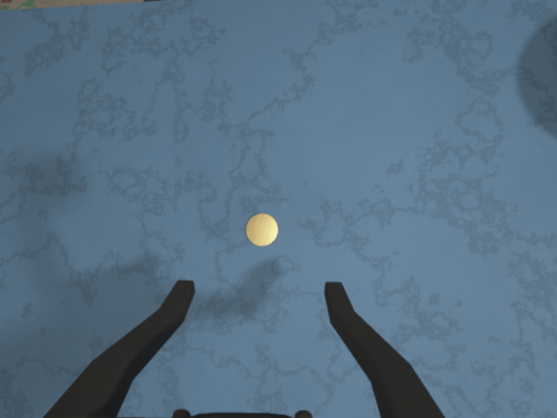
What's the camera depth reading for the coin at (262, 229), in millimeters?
214
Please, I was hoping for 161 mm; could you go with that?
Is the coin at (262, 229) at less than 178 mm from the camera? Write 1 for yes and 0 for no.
0
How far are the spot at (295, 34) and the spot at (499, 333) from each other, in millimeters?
258
